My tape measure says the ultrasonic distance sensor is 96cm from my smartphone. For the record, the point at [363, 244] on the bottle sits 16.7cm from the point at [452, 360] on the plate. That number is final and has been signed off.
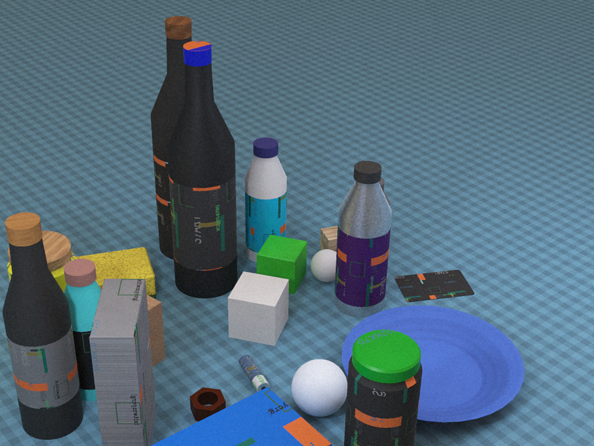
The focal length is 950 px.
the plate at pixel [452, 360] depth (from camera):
108.9cm
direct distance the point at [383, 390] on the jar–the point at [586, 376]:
32.6cm
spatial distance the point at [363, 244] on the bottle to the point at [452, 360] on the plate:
16.7cm
